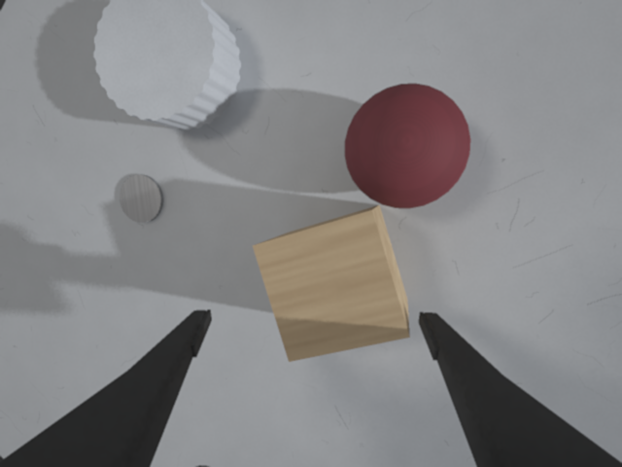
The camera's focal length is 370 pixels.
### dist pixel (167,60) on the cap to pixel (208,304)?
101 millimetres

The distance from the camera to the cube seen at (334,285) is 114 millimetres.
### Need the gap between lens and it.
114 millimetres

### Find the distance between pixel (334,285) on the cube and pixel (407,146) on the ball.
46 millimetres

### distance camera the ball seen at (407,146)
104 millimetres

